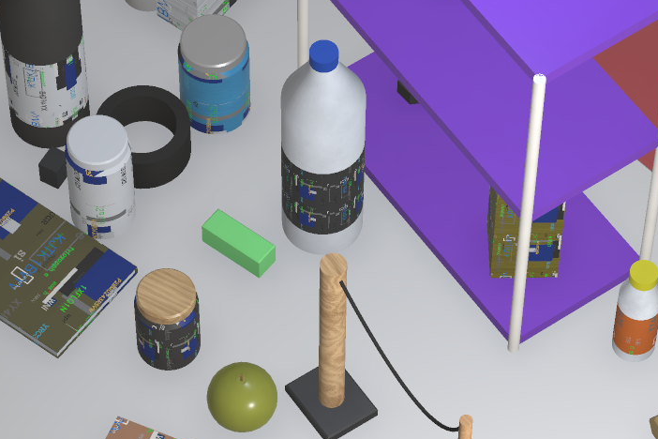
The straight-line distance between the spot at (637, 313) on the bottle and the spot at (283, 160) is 0.4 m.
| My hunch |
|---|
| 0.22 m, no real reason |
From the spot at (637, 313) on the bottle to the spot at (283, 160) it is 0.4 m.
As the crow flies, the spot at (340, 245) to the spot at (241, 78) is 0.21 m.
